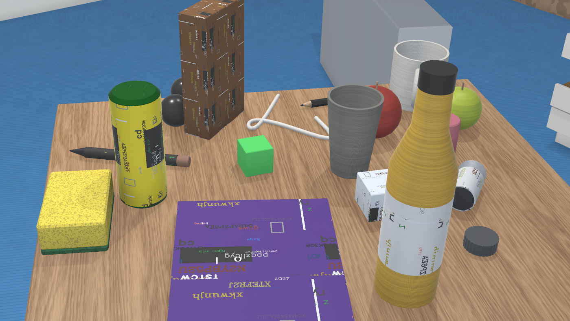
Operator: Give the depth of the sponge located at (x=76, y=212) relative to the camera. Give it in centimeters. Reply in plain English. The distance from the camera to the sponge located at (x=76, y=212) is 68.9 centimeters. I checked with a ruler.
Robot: The depth is 68.9 cm.
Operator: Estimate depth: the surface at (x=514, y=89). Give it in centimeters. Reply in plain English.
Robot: That's 261.5 cm.
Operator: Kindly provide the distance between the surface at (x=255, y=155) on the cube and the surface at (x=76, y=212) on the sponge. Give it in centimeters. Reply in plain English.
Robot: Straight line: 21 cm.
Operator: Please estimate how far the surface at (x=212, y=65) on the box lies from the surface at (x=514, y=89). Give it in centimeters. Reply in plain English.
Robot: I get 200.9 cm.
